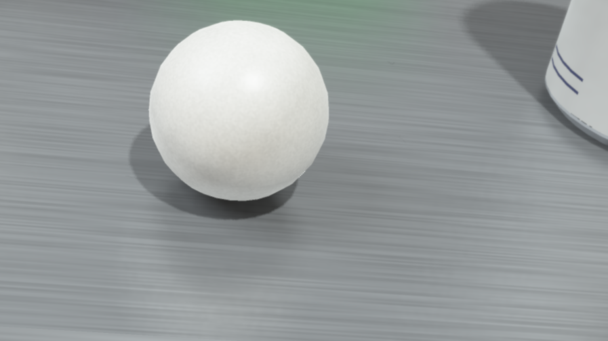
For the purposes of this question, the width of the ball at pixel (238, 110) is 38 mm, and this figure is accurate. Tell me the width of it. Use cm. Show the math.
Actual span ≈ 3.8 cm (your figure)
No estimate is needed, so the answer is 3.8 cm.
